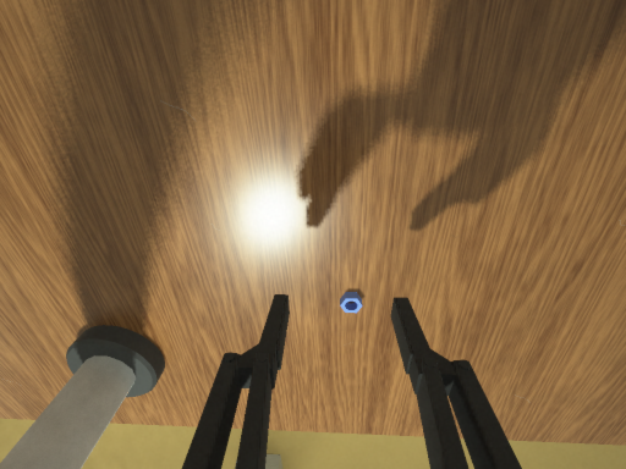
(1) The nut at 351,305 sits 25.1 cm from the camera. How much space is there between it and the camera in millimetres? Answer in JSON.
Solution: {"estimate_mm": 251}
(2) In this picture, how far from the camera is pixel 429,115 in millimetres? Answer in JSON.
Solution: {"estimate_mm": 176}
